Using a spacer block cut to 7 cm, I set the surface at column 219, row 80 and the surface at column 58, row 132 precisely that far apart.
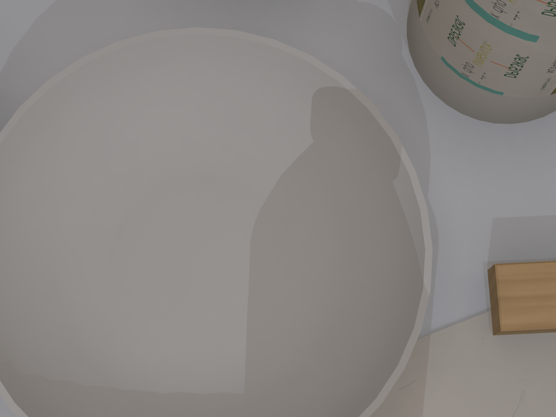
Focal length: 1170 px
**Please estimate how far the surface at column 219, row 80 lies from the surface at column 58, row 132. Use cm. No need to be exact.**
7

